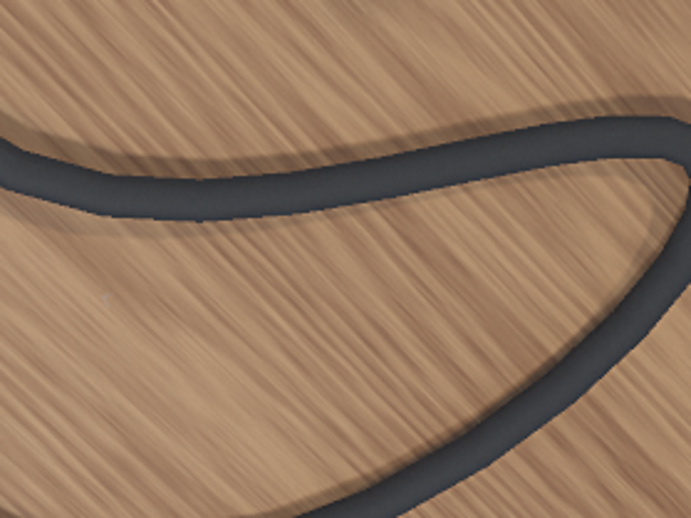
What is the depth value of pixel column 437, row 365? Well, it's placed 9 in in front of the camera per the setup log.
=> 9 in.
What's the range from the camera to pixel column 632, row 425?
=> 9.4 in.
